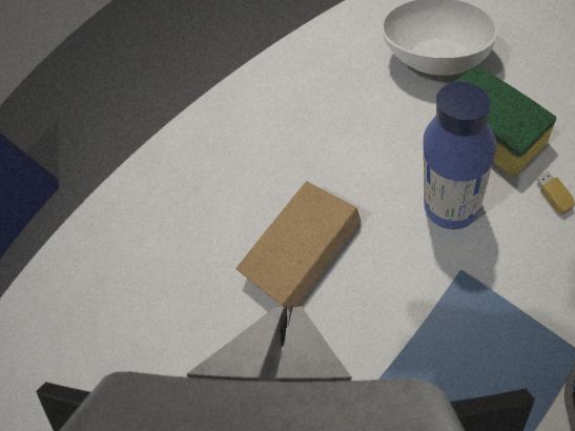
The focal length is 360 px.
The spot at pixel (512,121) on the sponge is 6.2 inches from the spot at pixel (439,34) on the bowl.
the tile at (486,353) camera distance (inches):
7.2
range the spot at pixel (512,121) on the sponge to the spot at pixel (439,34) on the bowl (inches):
6.2
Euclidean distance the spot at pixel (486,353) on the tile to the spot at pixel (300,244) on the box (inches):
5.6
